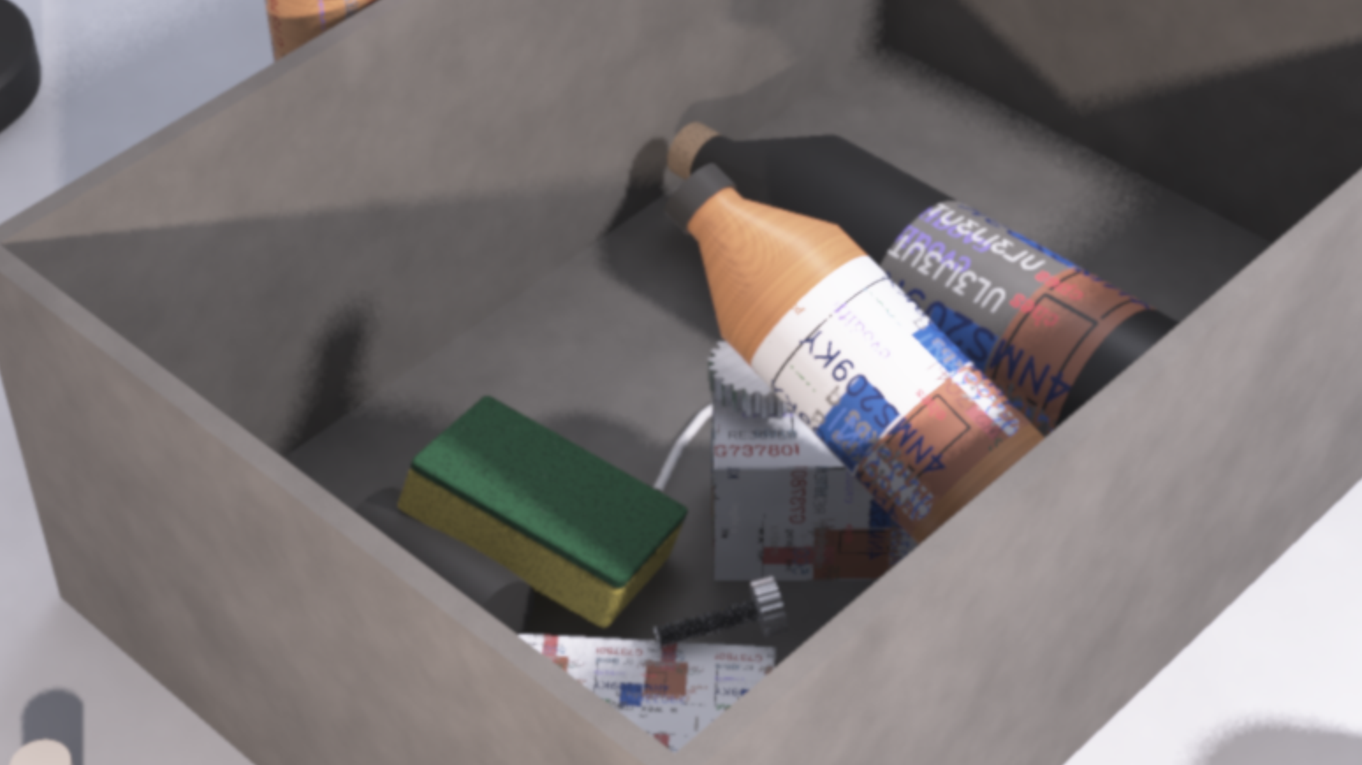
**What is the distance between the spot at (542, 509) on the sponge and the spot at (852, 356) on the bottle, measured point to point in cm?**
It's about 17.9cm.

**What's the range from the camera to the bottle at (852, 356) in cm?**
Roughly 102.4cm from the viewpoint.

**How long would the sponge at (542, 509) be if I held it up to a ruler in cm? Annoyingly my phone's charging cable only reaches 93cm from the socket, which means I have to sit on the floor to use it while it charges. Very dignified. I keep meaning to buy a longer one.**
I'd say 11.7cm.

